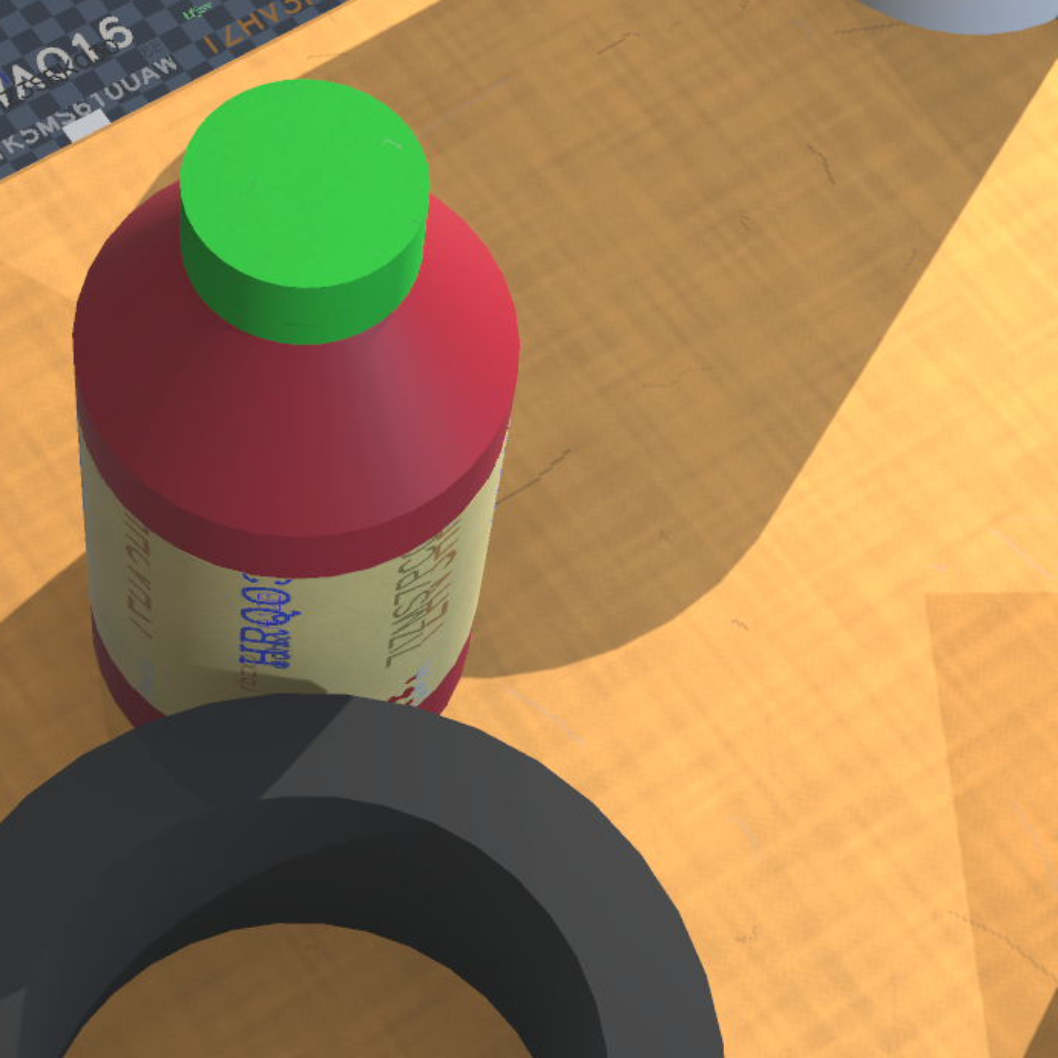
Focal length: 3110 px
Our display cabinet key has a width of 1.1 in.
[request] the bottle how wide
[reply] 2.2 in
